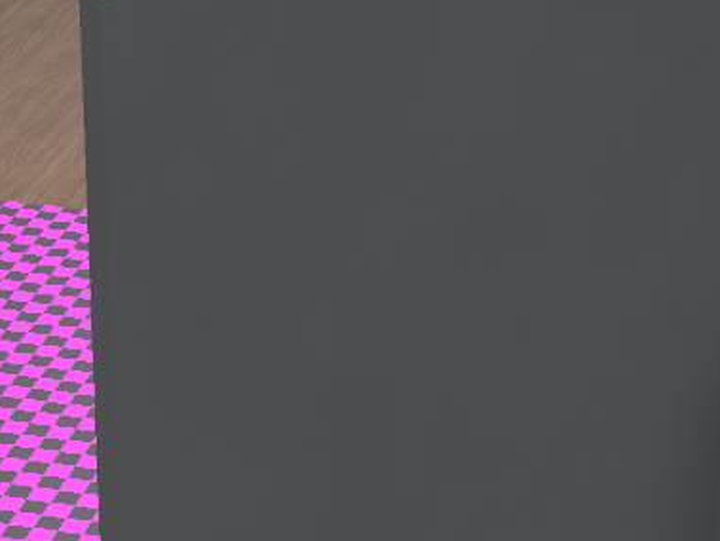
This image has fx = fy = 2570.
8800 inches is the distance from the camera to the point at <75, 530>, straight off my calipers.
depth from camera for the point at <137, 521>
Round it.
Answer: Around 25 inches
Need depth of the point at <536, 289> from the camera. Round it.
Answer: Around 28 inches
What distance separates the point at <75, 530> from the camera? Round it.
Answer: I think there's been a mix-up: it looks like 49 inches, not 8800 inches.
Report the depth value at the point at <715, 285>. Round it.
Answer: Around 30 inches
